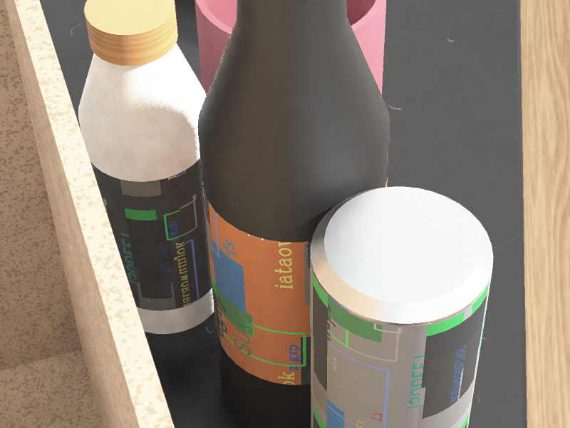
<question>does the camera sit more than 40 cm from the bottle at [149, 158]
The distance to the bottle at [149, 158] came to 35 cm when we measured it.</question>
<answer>no</answer>
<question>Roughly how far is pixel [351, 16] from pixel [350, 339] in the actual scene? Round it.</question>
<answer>~17 cm</answer>
